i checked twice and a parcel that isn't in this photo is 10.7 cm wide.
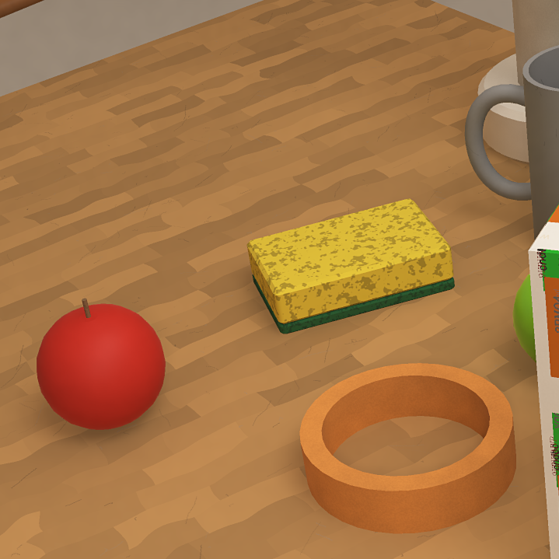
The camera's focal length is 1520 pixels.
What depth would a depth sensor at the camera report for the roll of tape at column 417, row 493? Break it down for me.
Physical span ≈ 9.3 cm
Opposite edges: (303, 457), (514, 439)
Apparent span = sqrt((514 - 303)^2 + (457 - 439)^2) = 212 px
Depth = focal length * physical span / apparent span = 1520 * 9.3 / 212 = 66.7 cm
